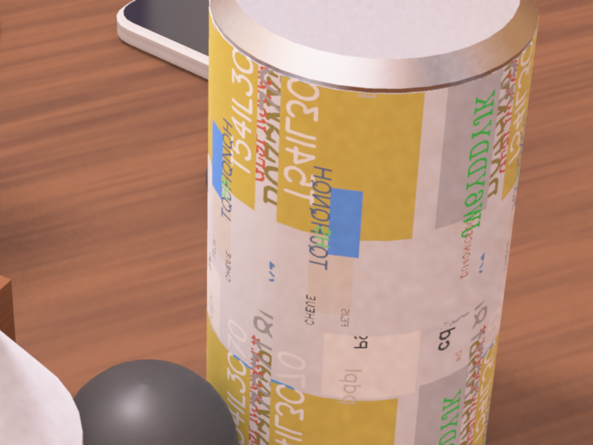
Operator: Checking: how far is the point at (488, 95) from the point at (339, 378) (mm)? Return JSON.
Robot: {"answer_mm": 71}
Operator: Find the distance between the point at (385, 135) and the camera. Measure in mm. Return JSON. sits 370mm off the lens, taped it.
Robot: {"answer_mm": 370}
